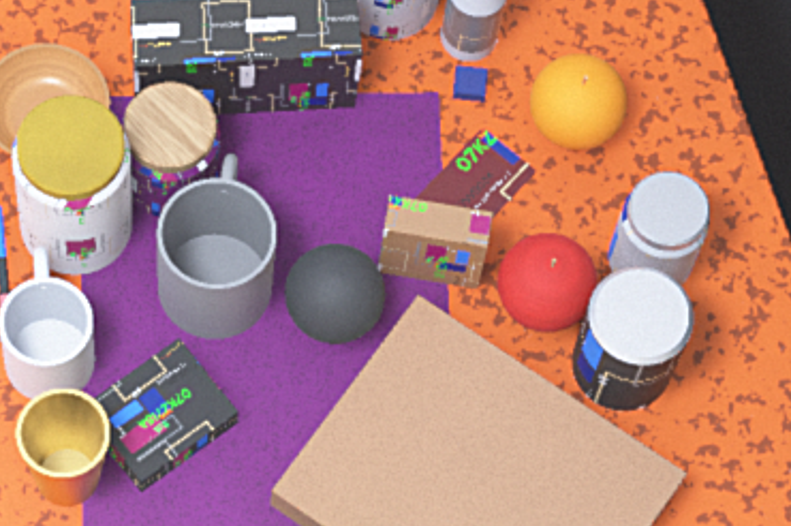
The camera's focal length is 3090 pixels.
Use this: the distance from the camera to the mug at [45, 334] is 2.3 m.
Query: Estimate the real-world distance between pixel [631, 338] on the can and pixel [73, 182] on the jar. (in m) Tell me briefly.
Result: 0.41 m
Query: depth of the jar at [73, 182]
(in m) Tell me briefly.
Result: The depth is 2.18 m.
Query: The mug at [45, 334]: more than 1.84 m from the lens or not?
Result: yes
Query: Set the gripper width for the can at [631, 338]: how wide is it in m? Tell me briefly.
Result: 0.07 m wide.
